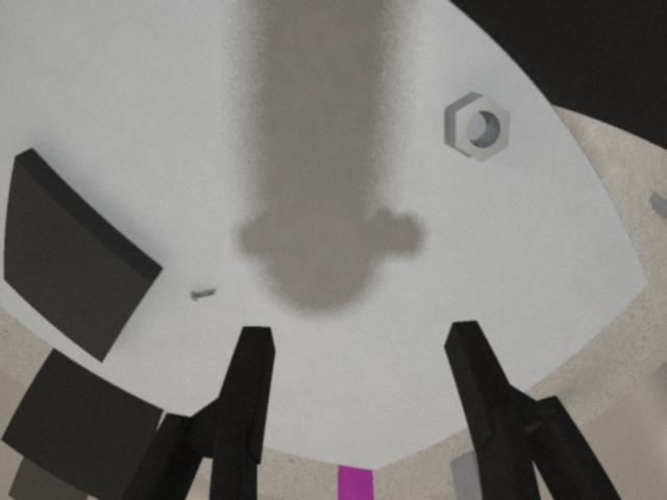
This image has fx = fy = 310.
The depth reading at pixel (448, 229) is 0.232 m.
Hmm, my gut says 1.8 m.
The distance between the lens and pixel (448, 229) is 0.232 m.
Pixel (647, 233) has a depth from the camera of 1.101 m.
